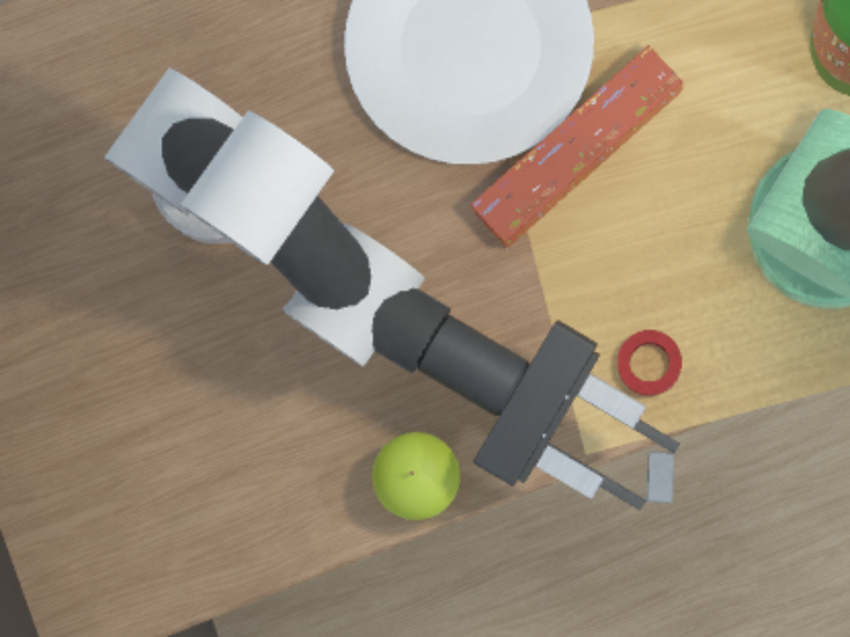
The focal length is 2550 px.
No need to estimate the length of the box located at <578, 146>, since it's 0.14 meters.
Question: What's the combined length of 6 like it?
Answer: Going by the figure you gave, it's 0.84 meters.

